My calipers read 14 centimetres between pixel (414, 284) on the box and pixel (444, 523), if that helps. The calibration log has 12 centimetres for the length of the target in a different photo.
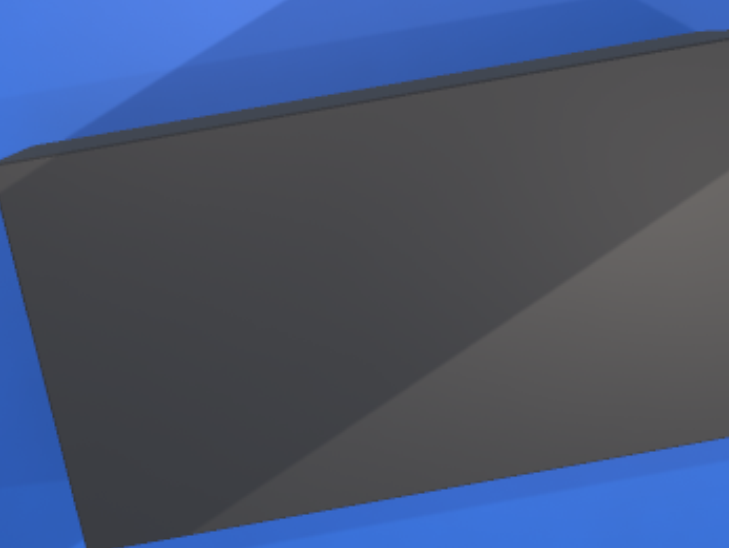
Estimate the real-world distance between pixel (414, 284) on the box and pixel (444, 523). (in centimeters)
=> 14
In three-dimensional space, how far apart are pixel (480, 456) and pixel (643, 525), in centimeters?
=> 12.9
